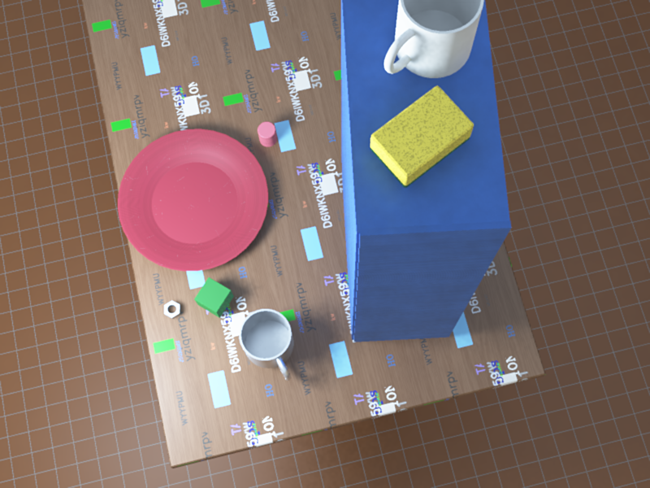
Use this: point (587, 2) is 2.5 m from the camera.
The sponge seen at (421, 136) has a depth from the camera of 1.014 m.
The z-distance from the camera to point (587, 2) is 2.5 m.
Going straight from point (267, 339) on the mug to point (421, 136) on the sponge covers 0.705 m.
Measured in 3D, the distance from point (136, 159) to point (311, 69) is 0.374 m.
